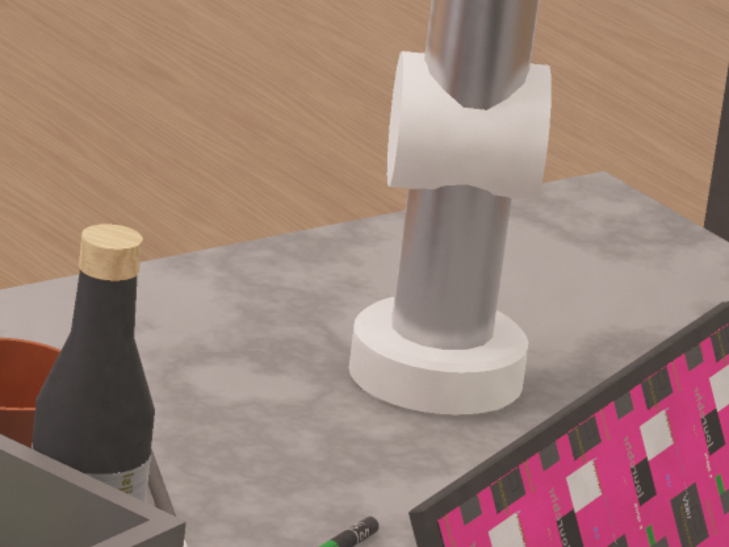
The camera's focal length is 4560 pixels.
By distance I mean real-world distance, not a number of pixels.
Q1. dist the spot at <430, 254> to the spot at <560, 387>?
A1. ~0.13 m

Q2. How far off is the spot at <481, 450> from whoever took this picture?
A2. ~2.61 m

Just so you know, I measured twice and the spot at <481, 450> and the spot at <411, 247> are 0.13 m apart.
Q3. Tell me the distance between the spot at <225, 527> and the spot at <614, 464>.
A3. ~0.33 m

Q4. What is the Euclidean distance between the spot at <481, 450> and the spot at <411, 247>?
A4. 0.13 m

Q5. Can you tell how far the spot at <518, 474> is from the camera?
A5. ~2.25 m

